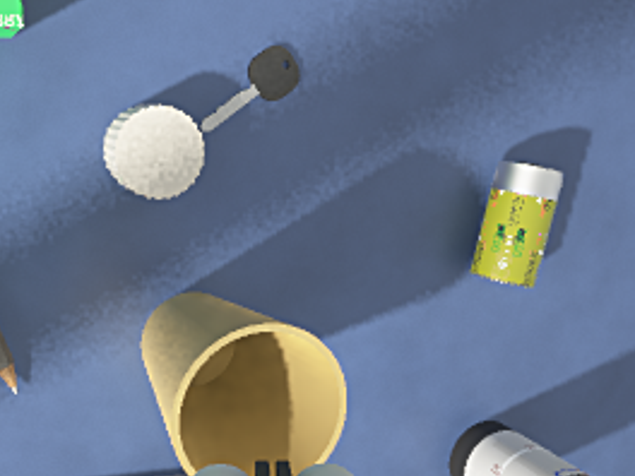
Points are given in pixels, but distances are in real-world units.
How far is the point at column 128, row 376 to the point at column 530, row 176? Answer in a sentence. They're about 224 millimetres apart.
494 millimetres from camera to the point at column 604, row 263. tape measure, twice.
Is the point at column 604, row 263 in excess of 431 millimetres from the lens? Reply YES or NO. YES
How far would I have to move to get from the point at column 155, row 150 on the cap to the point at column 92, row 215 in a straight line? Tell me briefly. Straight line: 46 millimetres.
